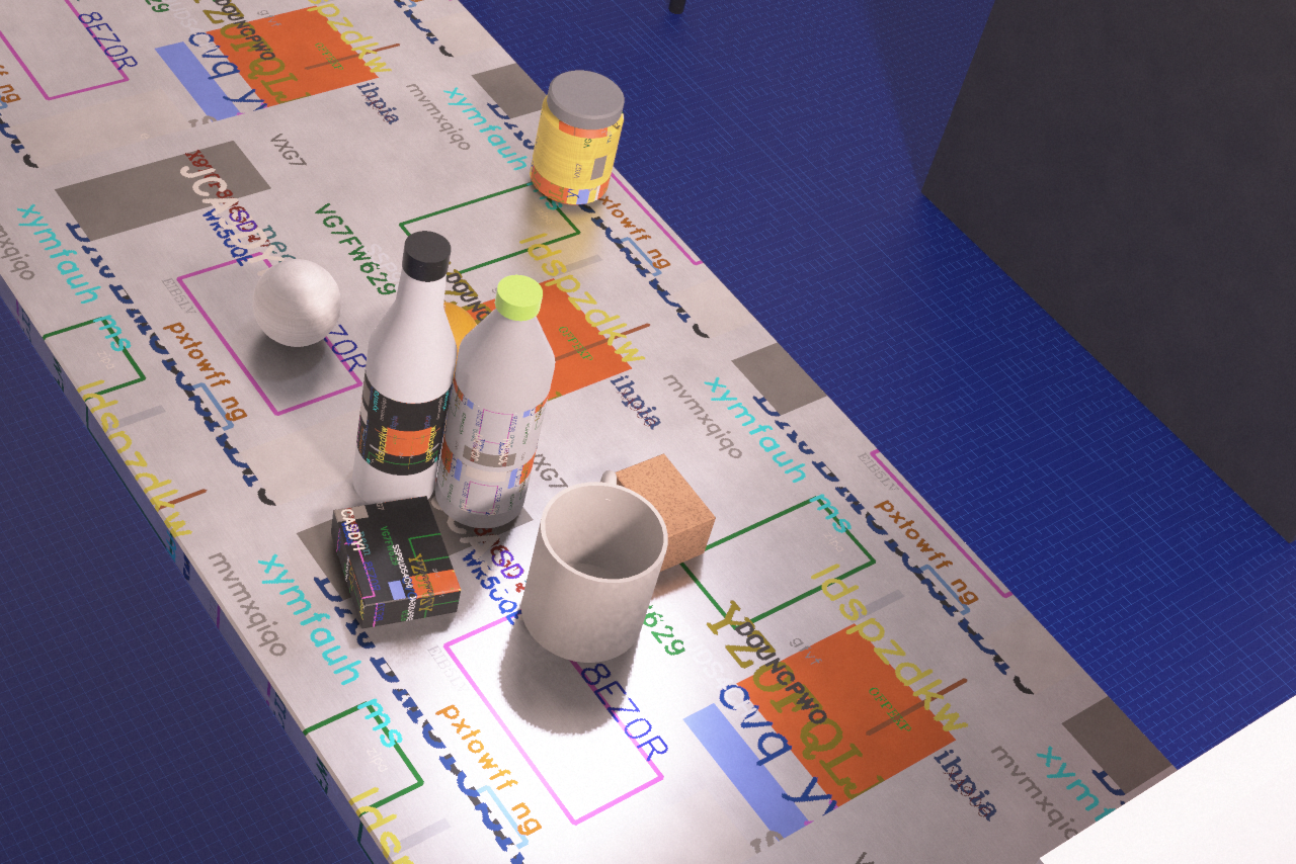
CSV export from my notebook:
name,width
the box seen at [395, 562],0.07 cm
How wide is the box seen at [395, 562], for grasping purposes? It looks closer to 0.07 m, so I'd double-check that 0.07 cm.
